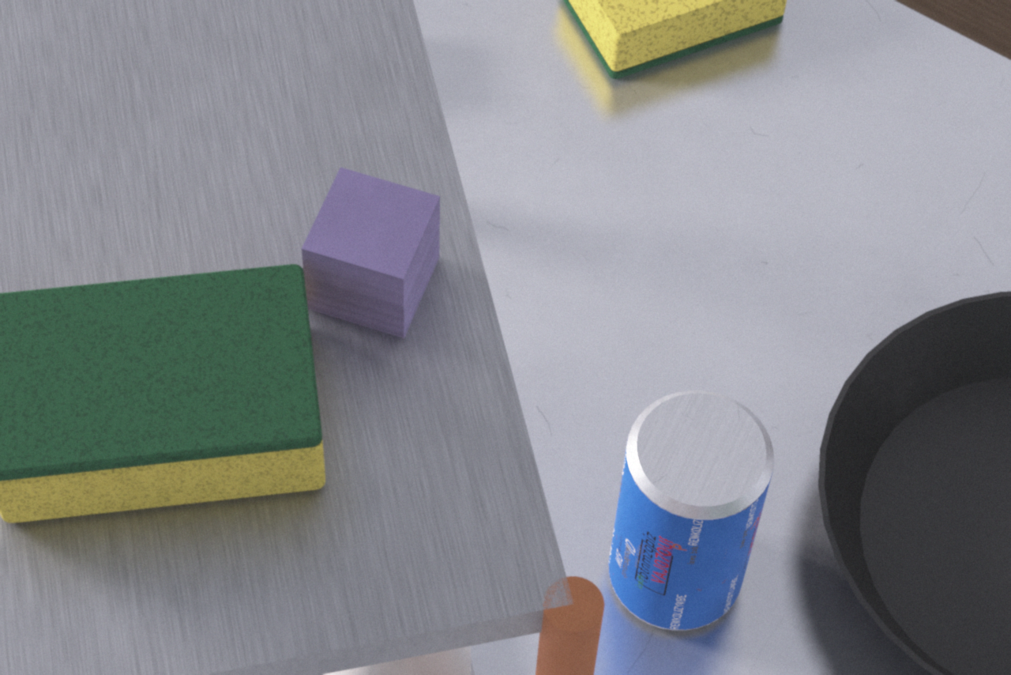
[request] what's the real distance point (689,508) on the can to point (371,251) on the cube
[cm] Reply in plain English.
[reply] A straight line from point (689,508) on the can to point (371,251) on the cube would be 28.4 cm long.
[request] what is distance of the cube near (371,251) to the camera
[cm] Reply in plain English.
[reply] The cube near (371,251) has a depth from the camera of 73.2 cm.
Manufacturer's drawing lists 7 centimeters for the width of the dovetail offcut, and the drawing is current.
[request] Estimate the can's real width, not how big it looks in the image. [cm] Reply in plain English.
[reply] The physical width of the can comes out to 6.4 cm.
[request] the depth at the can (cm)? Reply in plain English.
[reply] The can has a depth from the camera of 96.6 cm.
